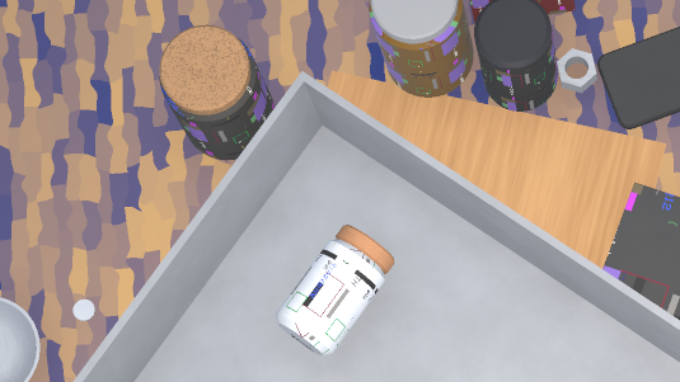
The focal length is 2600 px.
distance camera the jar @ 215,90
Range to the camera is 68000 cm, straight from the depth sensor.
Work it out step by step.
68000 cm can't be right, so I'll go by the picture.
Real size ≈ 8.0 cm
Edges: (176, 114), (257, 67)
Size in the image = √((257 - 176)² + (114 - 67)²) = 94 px
Distance from the camera = focal length · real size / size in the image = 2600 · 8.0 / 94 = 221.3 cm
